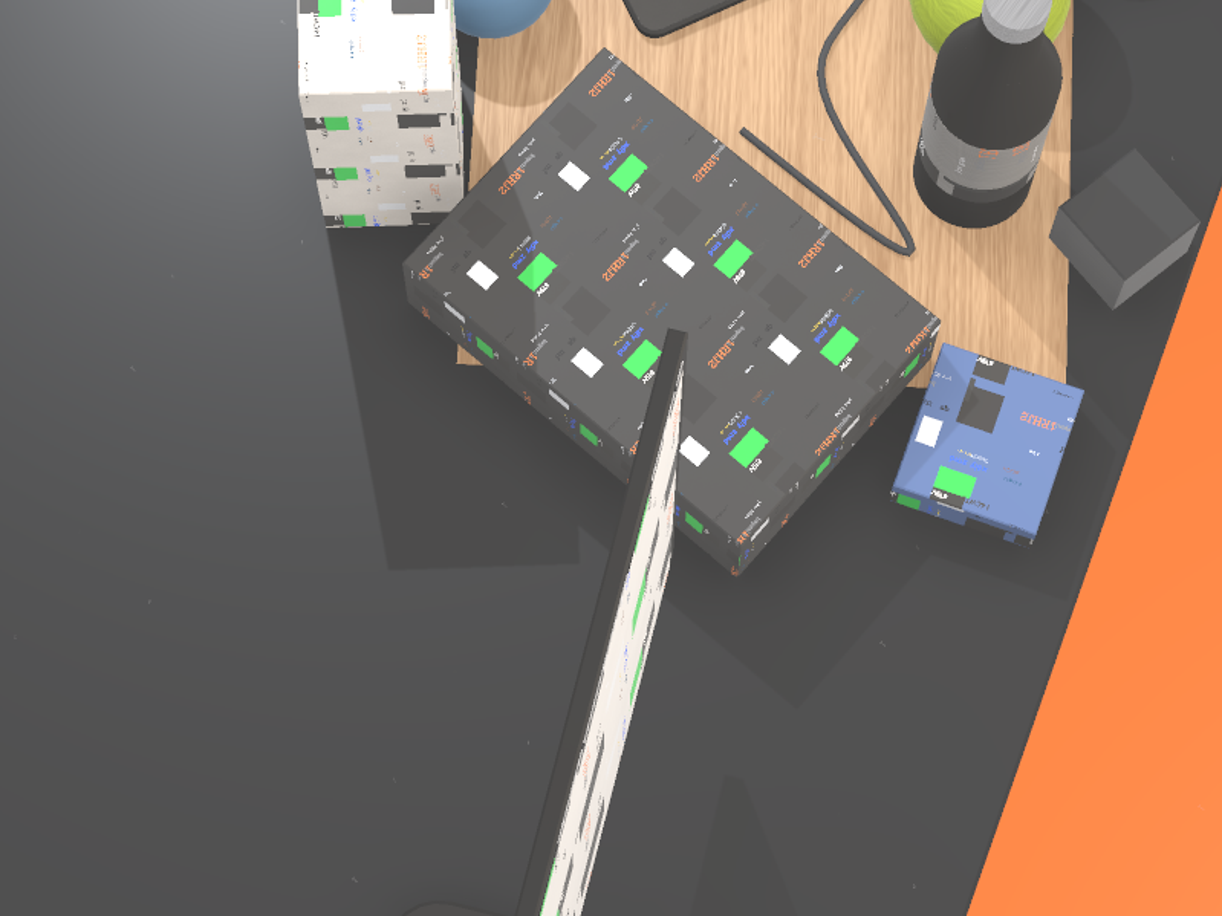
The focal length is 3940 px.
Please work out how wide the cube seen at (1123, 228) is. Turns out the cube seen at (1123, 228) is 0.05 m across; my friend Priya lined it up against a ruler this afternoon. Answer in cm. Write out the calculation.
Real span: about 5.0 cm (as stated)
Answer: 5.0 cm
